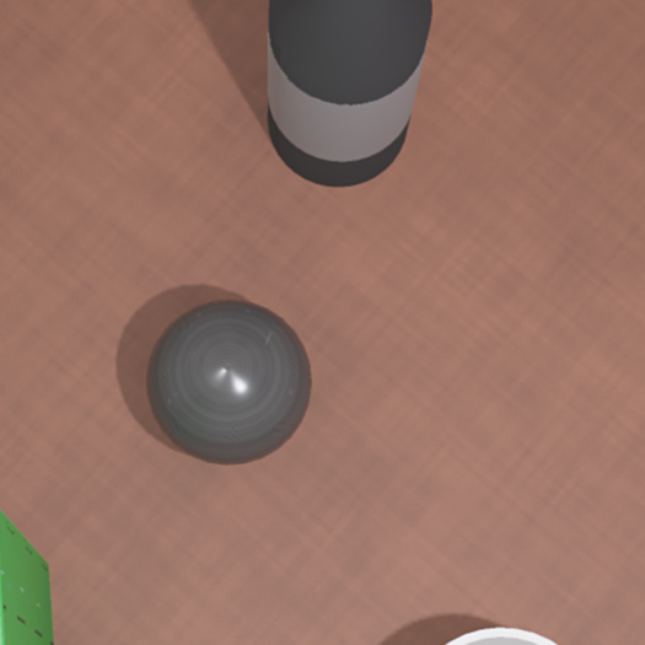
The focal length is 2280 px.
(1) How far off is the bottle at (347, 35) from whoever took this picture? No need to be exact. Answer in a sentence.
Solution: It's 81 centimetres away.
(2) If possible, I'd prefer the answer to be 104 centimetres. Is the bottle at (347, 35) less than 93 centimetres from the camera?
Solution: Yep.
